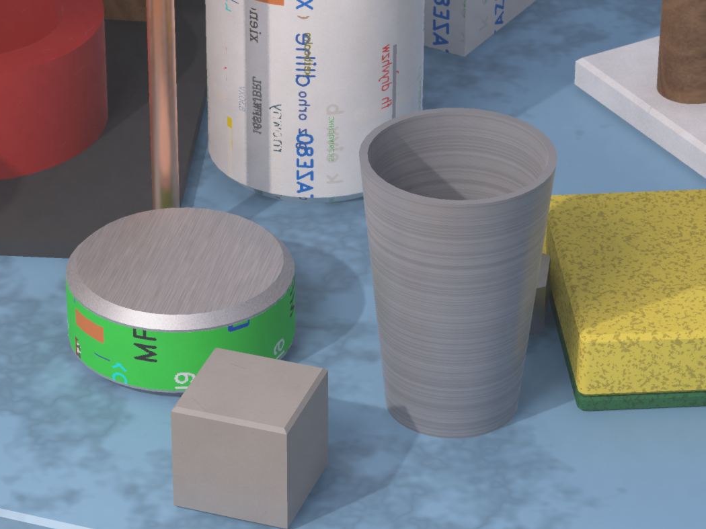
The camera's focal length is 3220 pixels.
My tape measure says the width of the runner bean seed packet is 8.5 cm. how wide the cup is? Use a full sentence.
Edge to edge, the cup spans 5.9 cm.
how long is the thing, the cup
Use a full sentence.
The longest visible dimension of the cup is 11.7 cm.
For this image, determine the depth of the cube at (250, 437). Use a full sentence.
The distance from the camera to the cube at (250, 437) is 108.9 cm.
